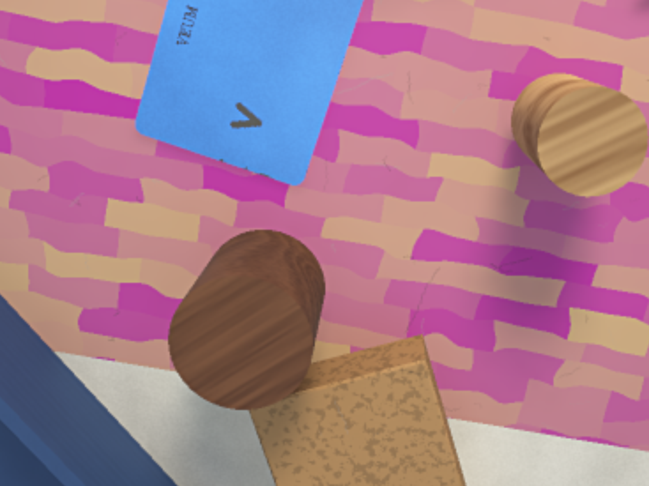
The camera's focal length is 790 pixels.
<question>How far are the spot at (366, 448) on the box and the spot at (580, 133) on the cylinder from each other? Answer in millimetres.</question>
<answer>119 millimeters.</answer>
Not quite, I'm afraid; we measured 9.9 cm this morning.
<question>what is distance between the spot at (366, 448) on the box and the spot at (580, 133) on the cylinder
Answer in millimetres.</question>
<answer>99 millimeters.</answer>
